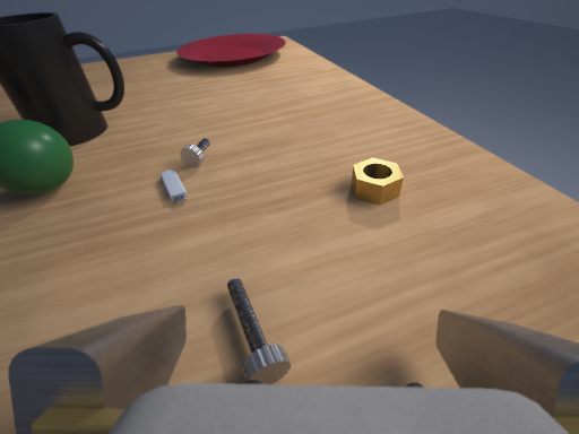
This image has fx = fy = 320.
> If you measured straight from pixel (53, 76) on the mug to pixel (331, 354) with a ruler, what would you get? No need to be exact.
13 inches
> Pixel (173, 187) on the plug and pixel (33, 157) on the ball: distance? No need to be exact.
4 inches
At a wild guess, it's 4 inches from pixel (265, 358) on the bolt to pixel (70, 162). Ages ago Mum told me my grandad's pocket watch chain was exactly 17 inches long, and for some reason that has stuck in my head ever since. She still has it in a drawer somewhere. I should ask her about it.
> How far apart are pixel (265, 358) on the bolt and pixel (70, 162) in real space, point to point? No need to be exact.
9 inches
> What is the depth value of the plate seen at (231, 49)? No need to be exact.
22 inches
